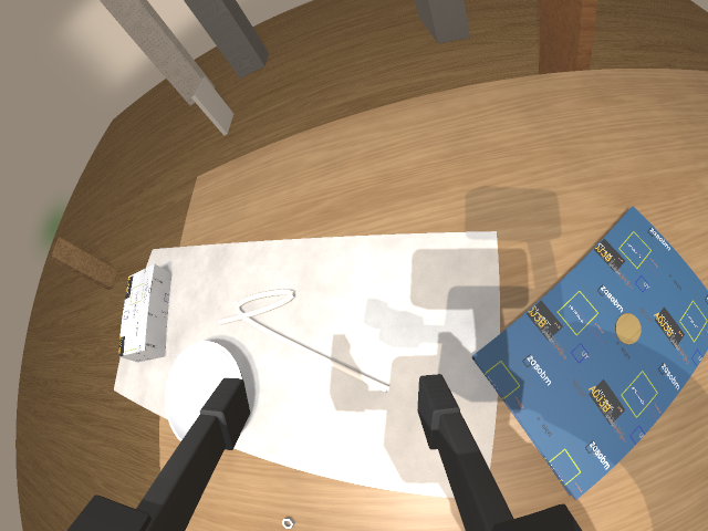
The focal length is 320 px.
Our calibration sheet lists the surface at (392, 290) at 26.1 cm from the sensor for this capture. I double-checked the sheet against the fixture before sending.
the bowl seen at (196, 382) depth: 28.1 cm
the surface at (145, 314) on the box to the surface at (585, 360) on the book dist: 41.7 cm
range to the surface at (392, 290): 26.1 cm
